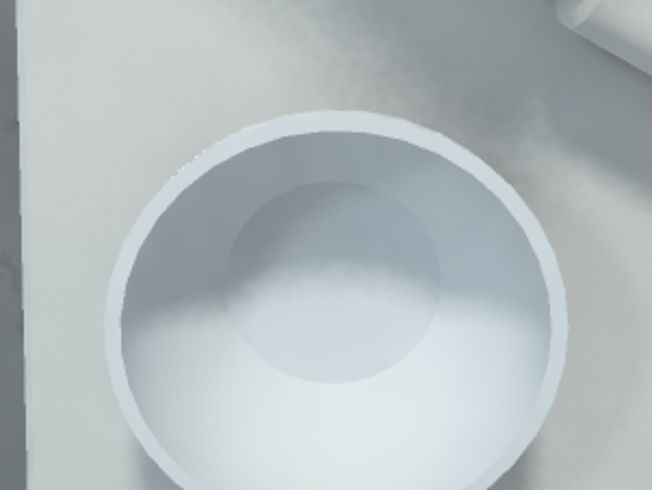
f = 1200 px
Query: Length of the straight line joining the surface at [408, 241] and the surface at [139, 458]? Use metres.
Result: 0.078
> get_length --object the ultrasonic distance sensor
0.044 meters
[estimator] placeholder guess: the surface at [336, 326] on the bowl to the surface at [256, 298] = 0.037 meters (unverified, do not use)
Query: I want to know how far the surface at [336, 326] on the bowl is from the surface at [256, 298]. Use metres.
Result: 0.018
